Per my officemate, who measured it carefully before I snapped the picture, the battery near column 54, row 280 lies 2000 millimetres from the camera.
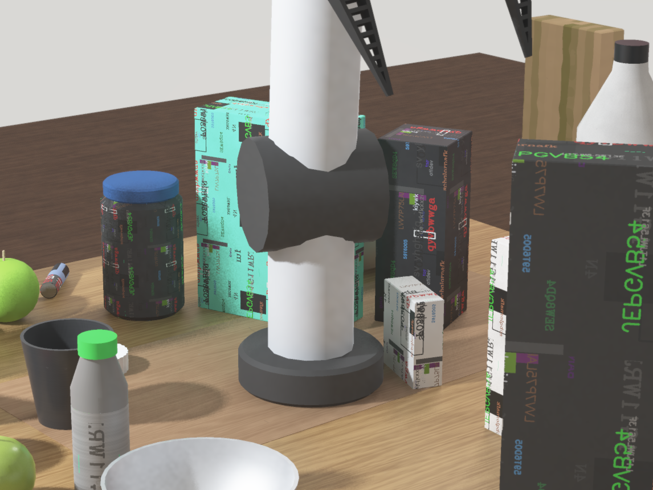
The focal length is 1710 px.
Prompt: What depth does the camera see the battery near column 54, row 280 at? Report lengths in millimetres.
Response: 2000 millimetres

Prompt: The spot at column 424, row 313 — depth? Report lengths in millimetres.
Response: 1713 millimetres

